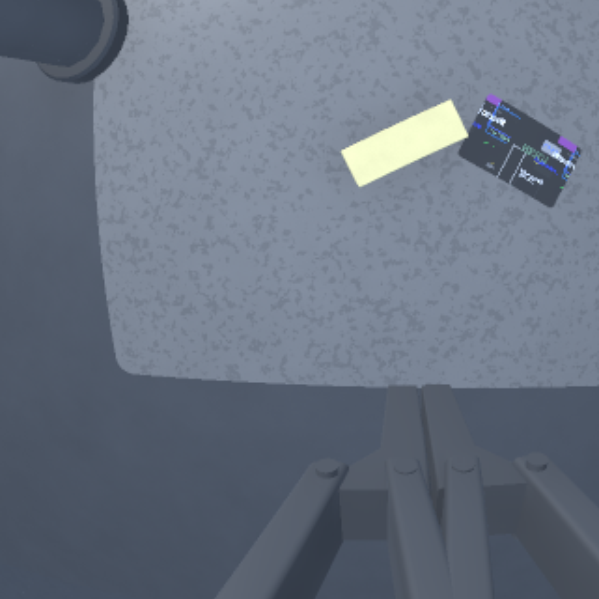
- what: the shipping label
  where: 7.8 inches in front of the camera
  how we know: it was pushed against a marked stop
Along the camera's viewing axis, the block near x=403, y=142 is 12.4 inches out.
